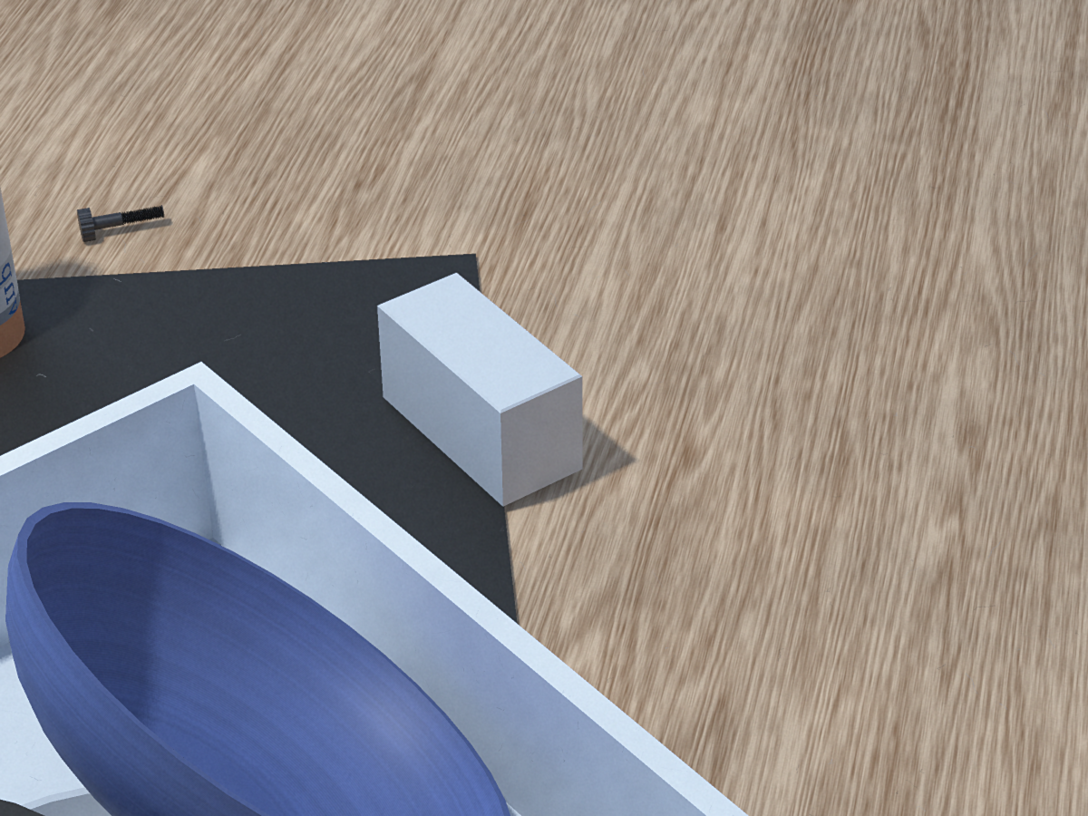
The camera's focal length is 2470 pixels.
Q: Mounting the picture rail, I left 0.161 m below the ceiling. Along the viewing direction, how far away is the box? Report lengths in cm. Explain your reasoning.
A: Actual size: about 9.8 cm
Endpoints: (389, 301), (575, 472)
Size in pixels = sqrt((575 - 389)^2 + (472 - 301)^2) = 253 px
Depth = focal length * actual size / size in pixels = 2470 * 9.8 / 253 = 95.7 cm
